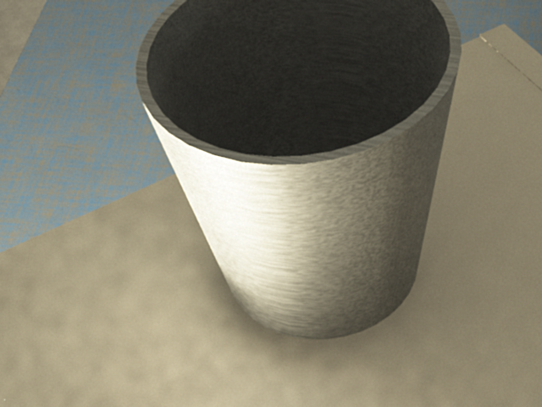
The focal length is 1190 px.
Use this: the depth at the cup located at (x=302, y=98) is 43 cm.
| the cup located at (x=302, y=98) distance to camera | 43 cm. |
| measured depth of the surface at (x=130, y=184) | 116 cm. |
